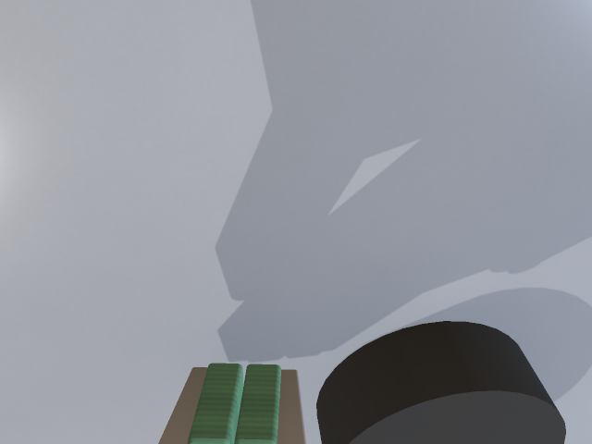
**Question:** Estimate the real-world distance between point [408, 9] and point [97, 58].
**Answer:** 0.045 metres.

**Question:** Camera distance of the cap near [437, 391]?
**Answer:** 0.099 metres.

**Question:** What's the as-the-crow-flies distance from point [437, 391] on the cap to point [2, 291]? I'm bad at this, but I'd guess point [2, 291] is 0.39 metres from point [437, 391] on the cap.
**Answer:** 0.086 metres.

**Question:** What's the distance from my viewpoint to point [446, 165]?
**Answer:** 0.089 metres.

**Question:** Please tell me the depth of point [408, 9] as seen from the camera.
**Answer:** 0.073 metres.

